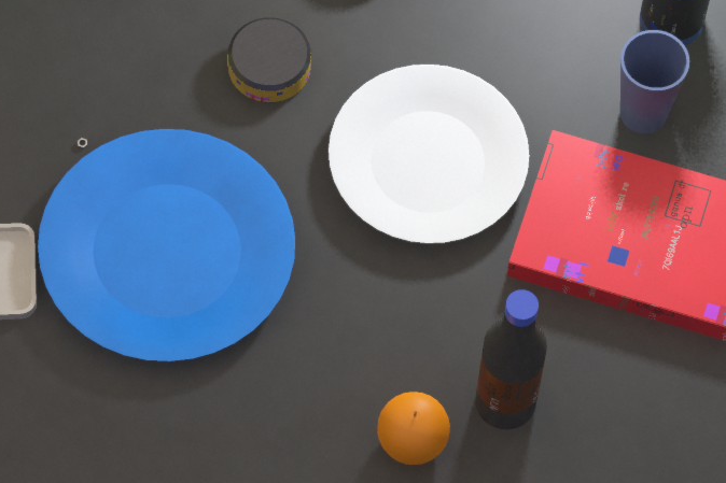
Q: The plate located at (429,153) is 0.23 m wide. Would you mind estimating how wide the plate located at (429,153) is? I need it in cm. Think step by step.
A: Real size ≈ 23.0 cm, as given
So the width is 23.0 cm.
